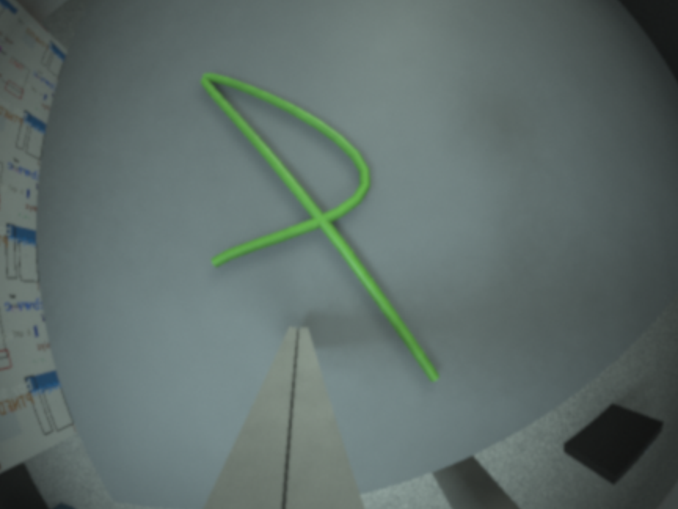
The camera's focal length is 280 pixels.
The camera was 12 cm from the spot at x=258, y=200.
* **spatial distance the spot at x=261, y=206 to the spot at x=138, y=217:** 6.6 cm.
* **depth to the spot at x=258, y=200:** 12 cm.
